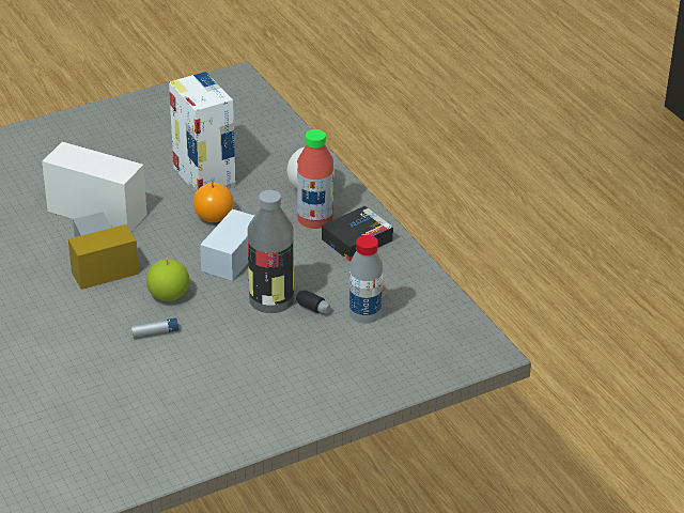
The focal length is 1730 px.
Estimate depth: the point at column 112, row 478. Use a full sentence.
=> In camera coordinates, the point at column 112, row 478 has a depth of 2.2 m.
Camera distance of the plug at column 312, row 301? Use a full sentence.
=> The z-distance from the camera to the plug at column 312, row 301 is 2.45 m.
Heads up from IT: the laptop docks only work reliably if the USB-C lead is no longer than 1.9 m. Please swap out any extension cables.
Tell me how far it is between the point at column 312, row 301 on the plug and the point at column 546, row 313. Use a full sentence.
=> The vector from the point at column 312, row 301 on the plug to the point at column 546, row 313 has a length of 1.31 m.
